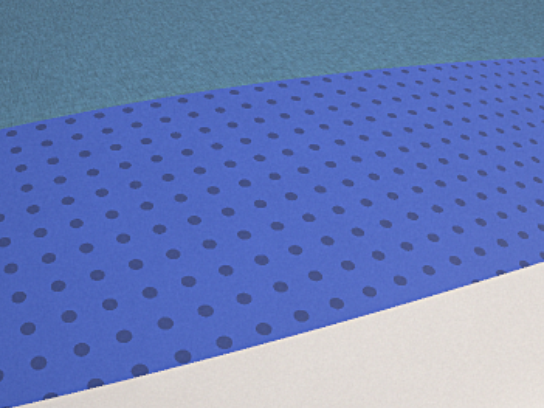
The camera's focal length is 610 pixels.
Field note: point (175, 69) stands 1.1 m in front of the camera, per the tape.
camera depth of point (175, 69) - 1.1 m
